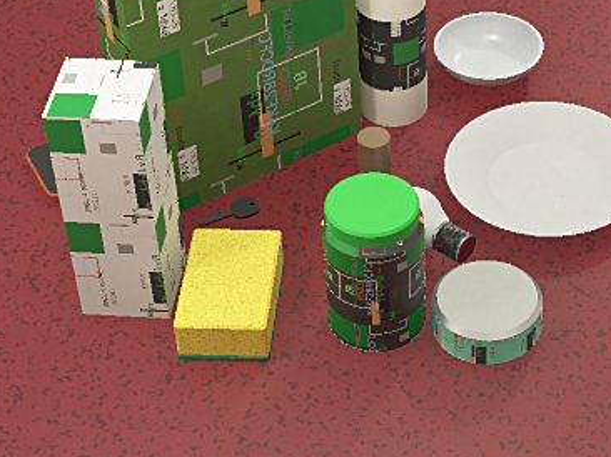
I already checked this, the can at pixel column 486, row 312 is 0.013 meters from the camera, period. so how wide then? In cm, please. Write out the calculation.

0.013 meters can't be right, so I'll go by the picture.
Distance from the camera ≈ 130.4 cm
Edges: (433, 312), (541, 312)
Size in pixels = 541 − 433 = 108 px
Focal length ≈ 1720 px
Actual size = distance from the camera × size in pixels / focal length = 130.4 × 108 / 1720 = 8.2 cm
